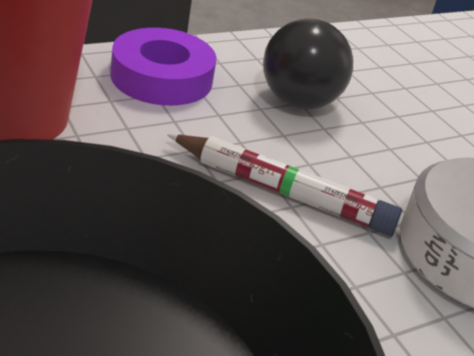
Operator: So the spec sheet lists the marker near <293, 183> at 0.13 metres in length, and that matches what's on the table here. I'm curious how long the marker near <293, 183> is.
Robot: 0.13 metres.
